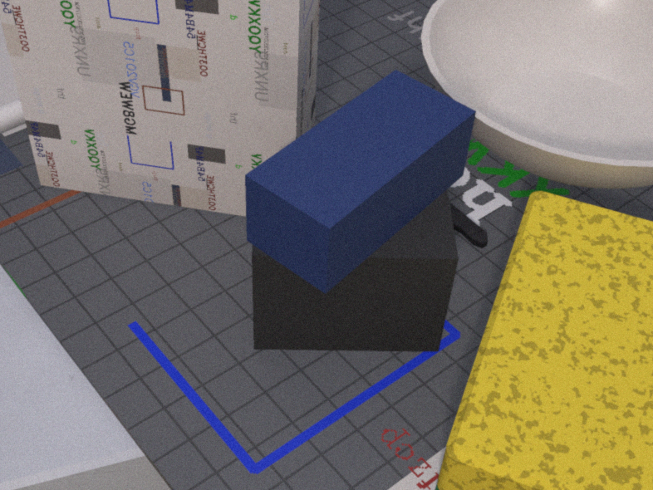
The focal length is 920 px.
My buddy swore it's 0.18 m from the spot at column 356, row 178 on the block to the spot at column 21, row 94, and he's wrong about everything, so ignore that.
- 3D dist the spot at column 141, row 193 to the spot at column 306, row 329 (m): 0.09
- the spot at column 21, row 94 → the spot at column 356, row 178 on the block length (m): 0.13
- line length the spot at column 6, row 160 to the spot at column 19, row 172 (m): 0.01
